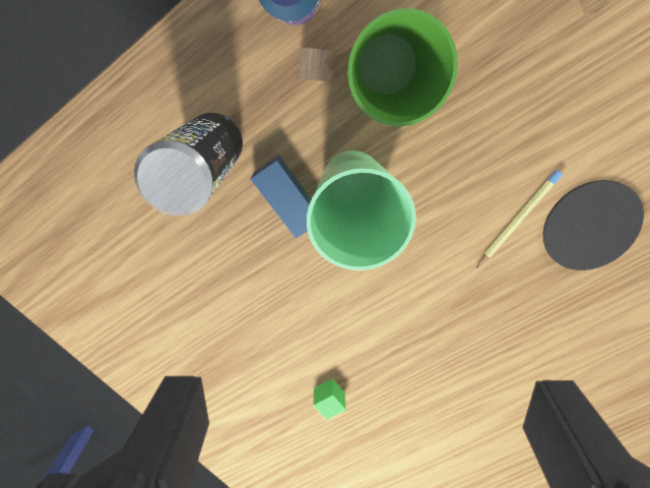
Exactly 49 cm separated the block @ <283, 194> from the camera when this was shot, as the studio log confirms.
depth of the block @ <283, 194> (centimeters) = 49
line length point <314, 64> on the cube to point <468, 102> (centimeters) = 17.5
